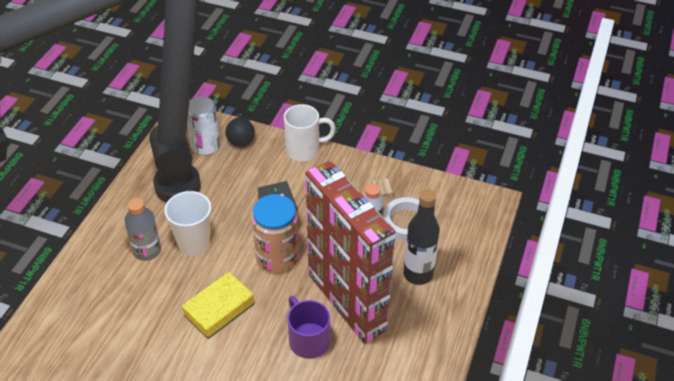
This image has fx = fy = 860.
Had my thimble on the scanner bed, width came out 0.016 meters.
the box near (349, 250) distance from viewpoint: 1.47 meters
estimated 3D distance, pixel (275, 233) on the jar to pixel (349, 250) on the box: 0.2 meters
